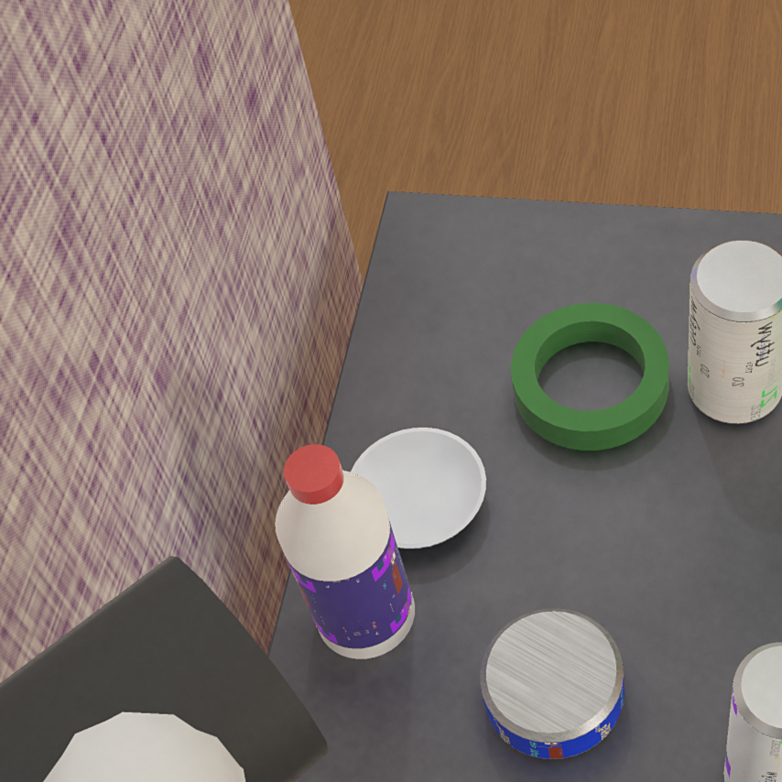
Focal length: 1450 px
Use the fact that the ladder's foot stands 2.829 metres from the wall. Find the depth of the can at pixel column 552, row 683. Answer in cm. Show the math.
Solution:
Actual size ≈ 8.4 cm
Edge pixels: (483, 701), (622, 666)
Size in pixels = √((622 - 483)² + (701 - 666)²) = 143 px
Depth = focal length · actual size / size in pixels = 1450 · 8.4 / 143 = 85.2 cm
